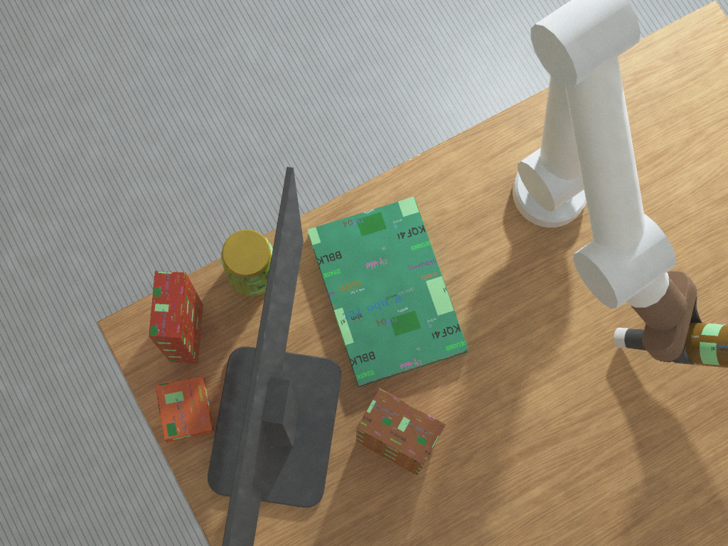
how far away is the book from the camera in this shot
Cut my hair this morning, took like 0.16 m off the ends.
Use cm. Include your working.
Physical size ≈ 25.0 cm
Endpoints: (362, 213), (413, 369)
Size in the image = √((413 - 362)² + (369 - 213)²) = 164 px
Focal length ≈ 1180 px
Distance = focal length · physical size / size in the image = 1180 · 25.0 / 164 = 179.9 cm
